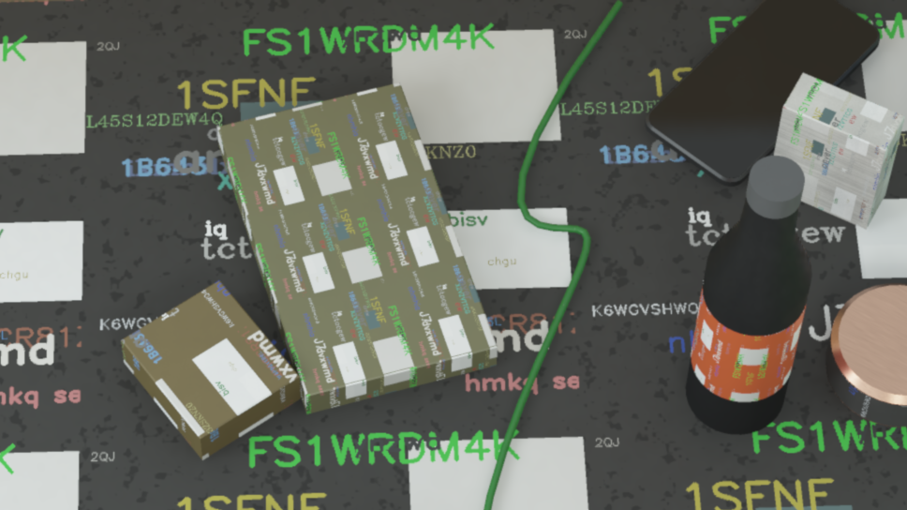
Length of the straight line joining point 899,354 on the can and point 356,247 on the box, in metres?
0.33
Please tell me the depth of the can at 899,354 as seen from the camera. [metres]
1.86
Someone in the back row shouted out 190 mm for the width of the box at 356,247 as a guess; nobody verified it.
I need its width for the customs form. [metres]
0.12
